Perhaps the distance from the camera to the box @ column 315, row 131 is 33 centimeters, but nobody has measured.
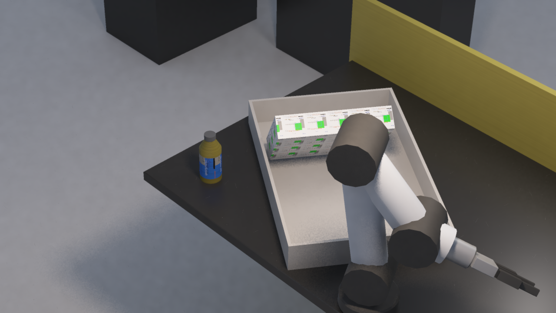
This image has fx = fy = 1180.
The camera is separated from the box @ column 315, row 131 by 294 centimeters.
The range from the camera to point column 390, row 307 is 264 centimeters.
